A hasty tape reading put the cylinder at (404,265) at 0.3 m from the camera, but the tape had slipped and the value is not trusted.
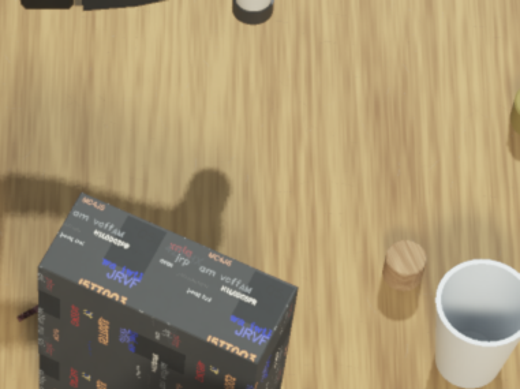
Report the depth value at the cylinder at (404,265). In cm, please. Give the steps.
Actual size ≈ 2.8 cm
Opposite edges: (386, 260), (424, 270)
Size in pixels = √((424 - 386)² + (270 - 260)²) = 39 px
Focal length ≈ 2600 px
Distance from the camera = focal length × actual size / size in pixels = 2600 × 2.8 / 39 = 186.7 cm
